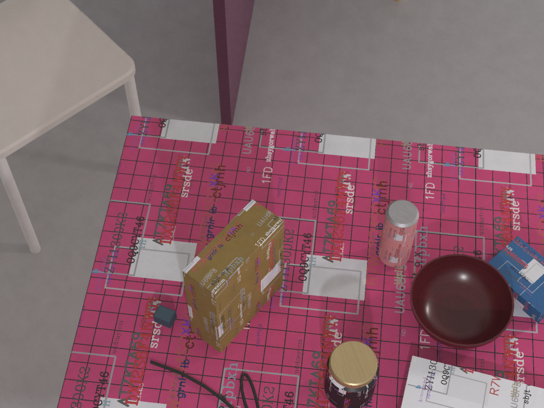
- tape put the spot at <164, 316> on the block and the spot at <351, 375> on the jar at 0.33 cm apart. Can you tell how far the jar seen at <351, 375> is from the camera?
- 1.4 meters
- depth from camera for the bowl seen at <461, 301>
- 1.57 meters
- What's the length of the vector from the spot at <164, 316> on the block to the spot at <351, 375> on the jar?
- About 0.33 meters, going by the photo. Is 0.33 cm a typo?
